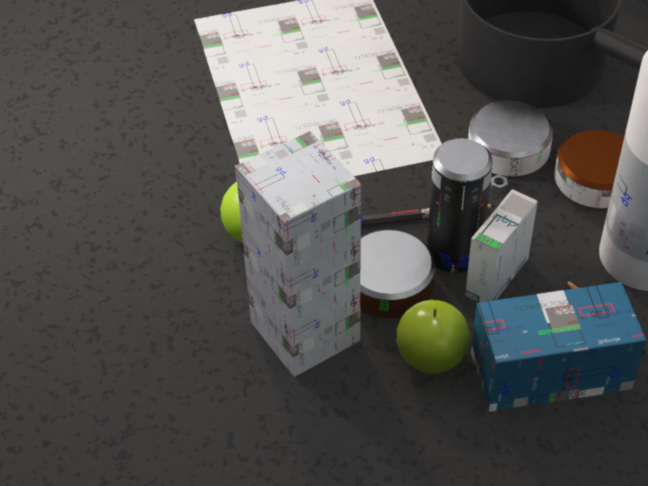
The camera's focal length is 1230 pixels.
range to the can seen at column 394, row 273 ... 112.8 cm
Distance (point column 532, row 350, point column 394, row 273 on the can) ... 16.5 cm
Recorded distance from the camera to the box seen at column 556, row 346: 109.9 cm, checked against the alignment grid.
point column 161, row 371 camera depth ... 118.5 cm
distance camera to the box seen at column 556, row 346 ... 109.9 cm
